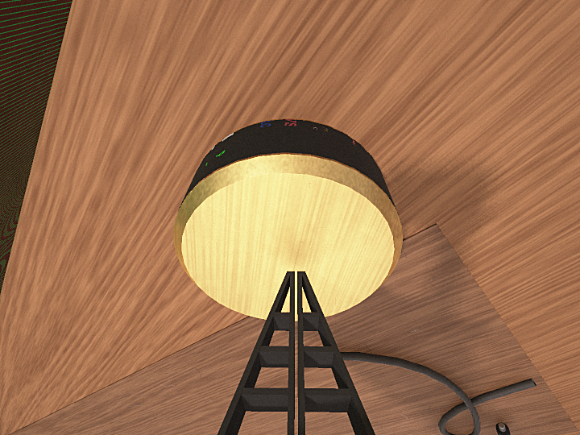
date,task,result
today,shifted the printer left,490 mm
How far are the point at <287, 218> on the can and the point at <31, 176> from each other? 117 mm
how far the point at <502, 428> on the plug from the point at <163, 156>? 378 mm
